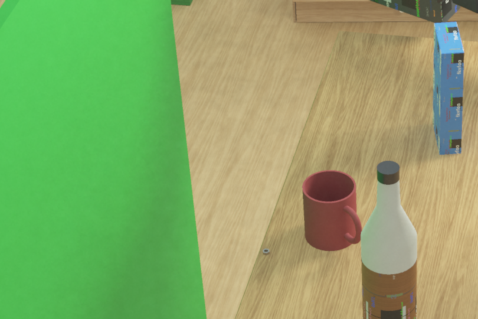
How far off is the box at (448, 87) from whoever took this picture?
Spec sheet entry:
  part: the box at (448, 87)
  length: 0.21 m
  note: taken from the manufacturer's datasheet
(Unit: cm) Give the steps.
Real size ~ 21.0 cm (your figure)
Edge pixels: (447, 154), (449, 22)
Apparent size = sqrt((449 - 447)**2 + (154 - 22)**2) = 132 px
Focal length ~ 1530 px
Distance = focal length * real size / apparent size = 1530 * 21.0 / 132 = 243.4 cm
